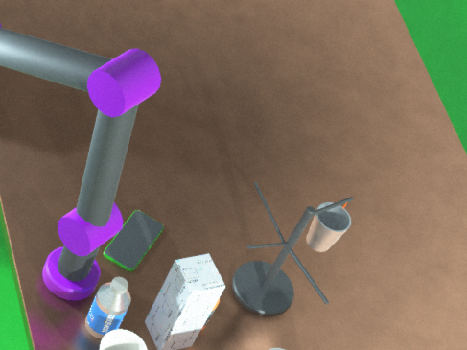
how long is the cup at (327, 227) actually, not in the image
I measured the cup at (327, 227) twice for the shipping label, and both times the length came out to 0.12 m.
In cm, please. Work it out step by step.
Real size ≈ 12.0 cm (given)
There's nothing to calculate: the length is 12.0 cm.
